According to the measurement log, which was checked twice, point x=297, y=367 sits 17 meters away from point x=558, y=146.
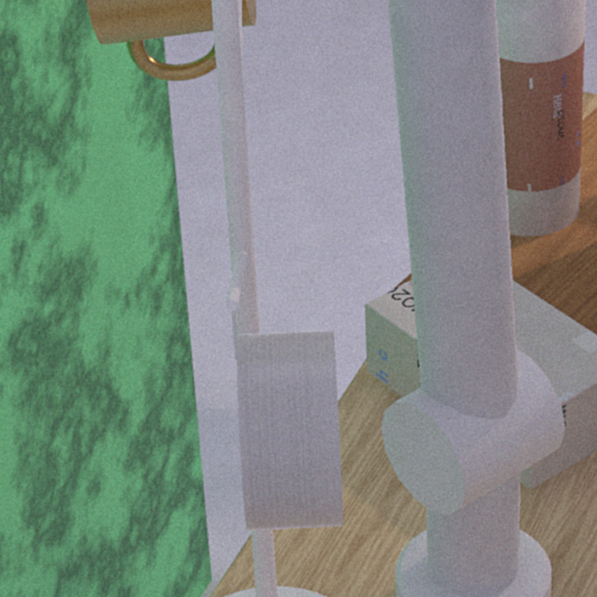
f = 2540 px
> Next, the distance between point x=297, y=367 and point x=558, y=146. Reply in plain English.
Roughly 0.65 meters. The 17 meters figure must have the wrong number or unit.
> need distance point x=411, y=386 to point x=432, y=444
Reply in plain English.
I'd say 0.27 meters.
